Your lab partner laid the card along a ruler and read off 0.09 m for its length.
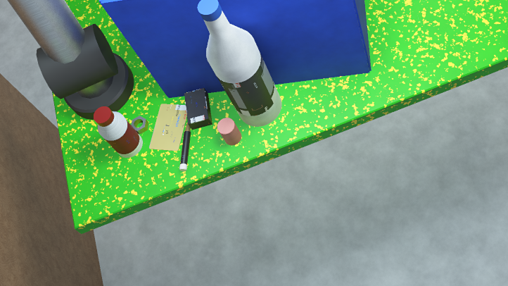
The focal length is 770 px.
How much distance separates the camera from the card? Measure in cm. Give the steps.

Actual size ≈ 9.0 cm (from the question)
Endpoints: (163, 149), (174, 104)
Apparent size = √((174 − 163)² + (149 − 104)²) = 46 px
Depth = focal length × actual size ÷ apparent size = 770 × 9.0 ÷ 46 = 150.7 cm
